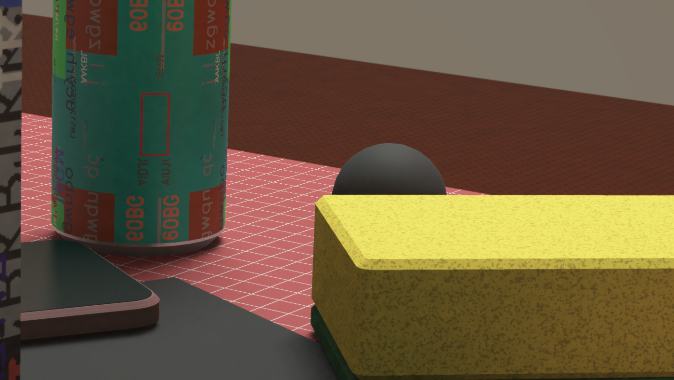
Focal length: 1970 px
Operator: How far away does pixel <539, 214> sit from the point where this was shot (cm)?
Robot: Close to 50.1 cm.
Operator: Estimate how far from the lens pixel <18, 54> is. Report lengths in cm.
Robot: Pixel <18, 54> sits about 32.9 cm away.
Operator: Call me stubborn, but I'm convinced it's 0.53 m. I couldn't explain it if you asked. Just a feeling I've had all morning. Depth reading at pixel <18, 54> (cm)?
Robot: Estimated at 32.9 cm.
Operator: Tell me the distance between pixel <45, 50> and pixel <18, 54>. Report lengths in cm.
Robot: Close to 528.3 cm.
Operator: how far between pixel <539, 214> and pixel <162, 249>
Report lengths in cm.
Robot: Around 13.3 cm.
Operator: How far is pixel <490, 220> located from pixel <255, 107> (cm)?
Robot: I get 435.5 cm.
